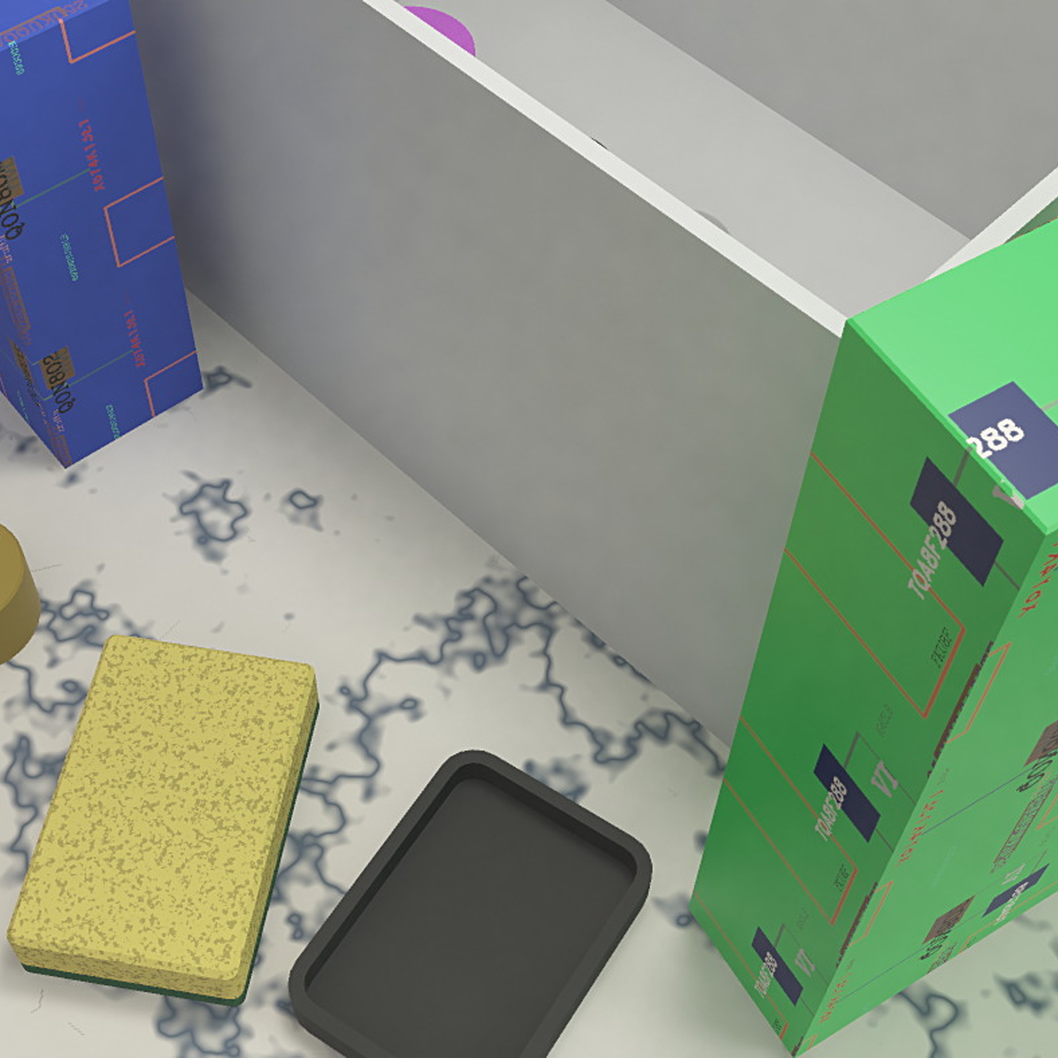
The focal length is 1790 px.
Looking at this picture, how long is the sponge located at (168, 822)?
approx. 115 mm

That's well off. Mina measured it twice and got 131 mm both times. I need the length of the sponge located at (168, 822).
131 mm

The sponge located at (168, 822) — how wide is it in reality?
approx. 87 mm

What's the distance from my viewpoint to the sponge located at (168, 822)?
approx. 653 mm

